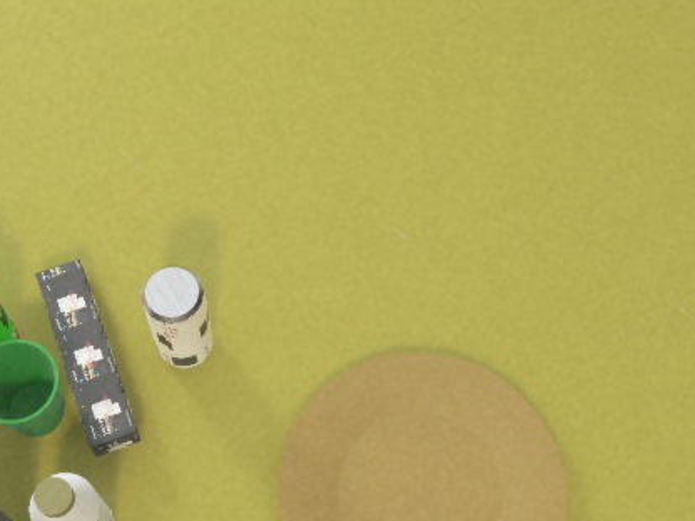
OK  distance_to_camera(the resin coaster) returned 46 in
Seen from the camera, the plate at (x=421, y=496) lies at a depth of 40.8 in.
